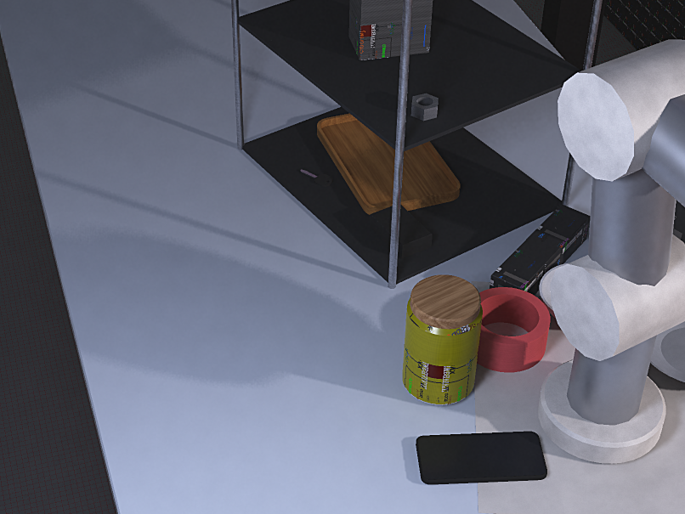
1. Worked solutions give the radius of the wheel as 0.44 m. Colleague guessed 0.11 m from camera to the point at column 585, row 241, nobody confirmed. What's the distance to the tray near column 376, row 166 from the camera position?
1.88 m.
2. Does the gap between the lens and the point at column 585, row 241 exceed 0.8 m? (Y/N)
Y.
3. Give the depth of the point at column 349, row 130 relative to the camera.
1.95 m.
